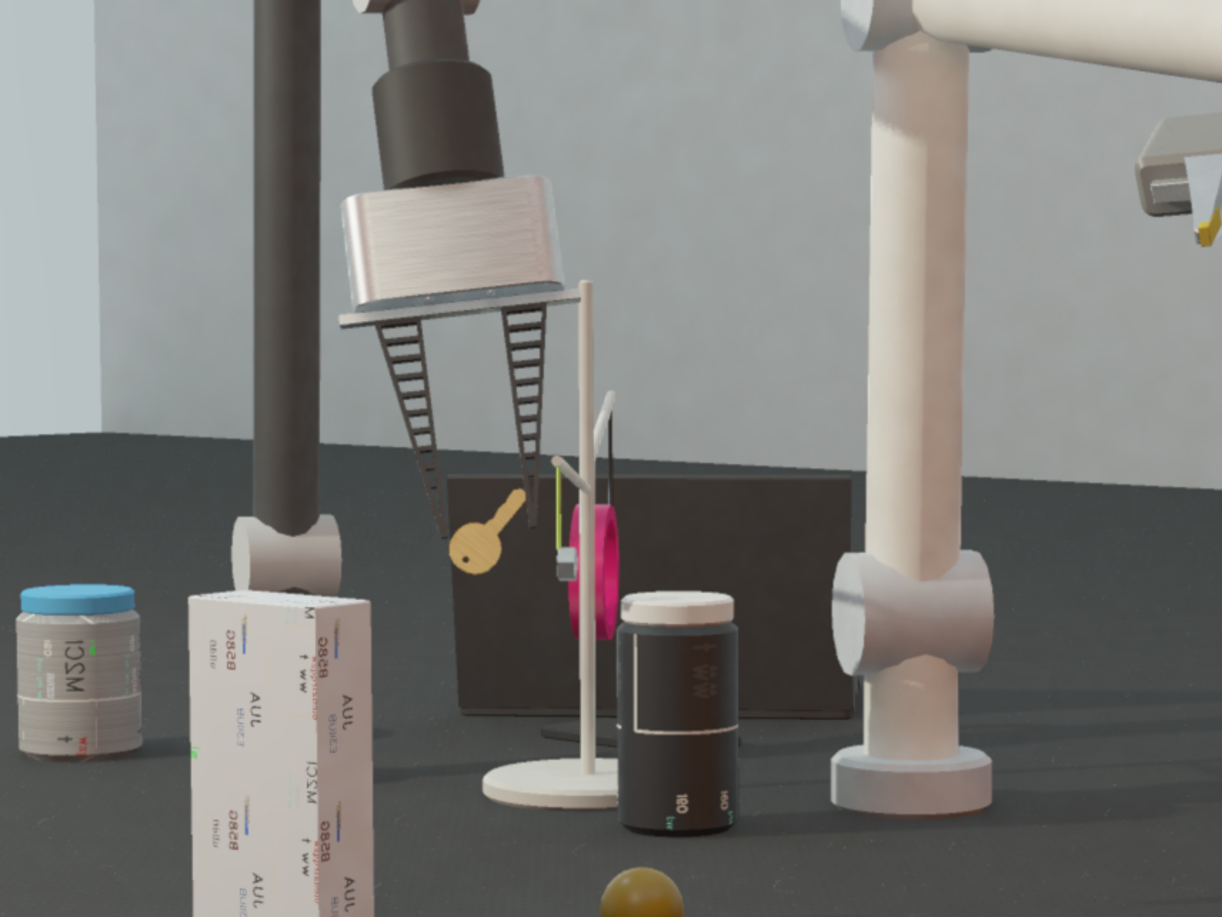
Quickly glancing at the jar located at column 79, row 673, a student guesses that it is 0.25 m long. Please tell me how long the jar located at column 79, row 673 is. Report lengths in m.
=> 0.12 m
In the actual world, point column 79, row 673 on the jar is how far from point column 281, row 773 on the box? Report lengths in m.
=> 0.68 m
